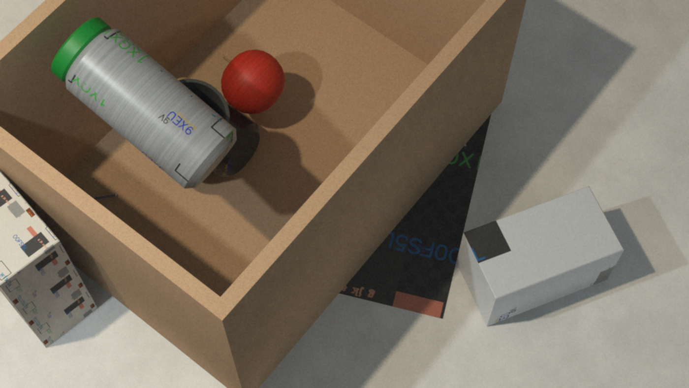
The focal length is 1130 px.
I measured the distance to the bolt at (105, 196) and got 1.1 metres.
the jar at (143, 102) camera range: 0.9 metres
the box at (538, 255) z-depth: 1 metre
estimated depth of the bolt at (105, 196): 1.1 metres
